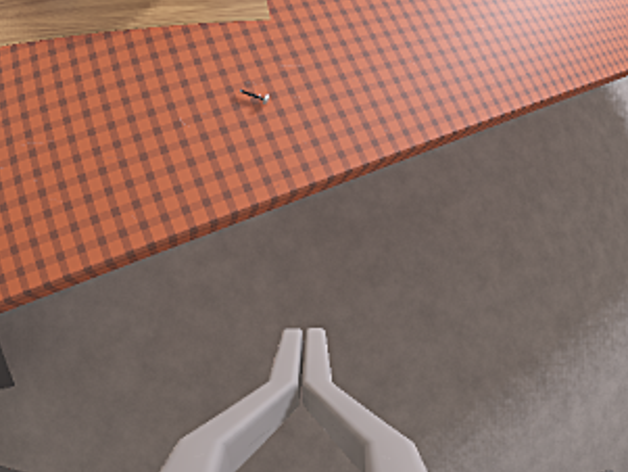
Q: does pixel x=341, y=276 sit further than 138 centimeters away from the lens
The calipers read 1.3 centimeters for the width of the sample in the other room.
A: nope
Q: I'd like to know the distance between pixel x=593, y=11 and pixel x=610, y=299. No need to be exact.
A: Somewhere around 122 centimeters.
